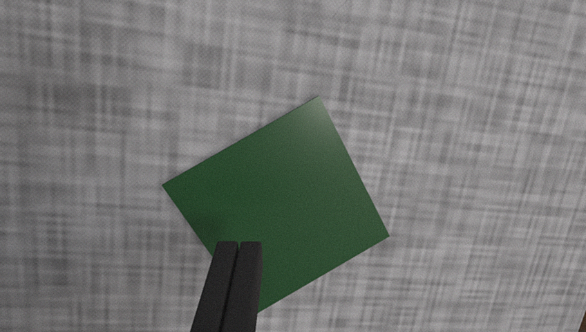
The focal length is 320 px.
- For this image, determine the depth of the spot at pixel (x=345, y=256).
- Roughly 20.4 centimeters from the viewpoint.
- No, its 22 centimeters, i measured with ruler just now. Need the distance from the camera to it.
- 22 centimeters, going by the figure you gave.
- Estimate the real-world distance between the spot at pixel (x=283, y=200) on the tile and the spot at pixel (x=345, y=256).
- Straight line: 6.1 centimeters.
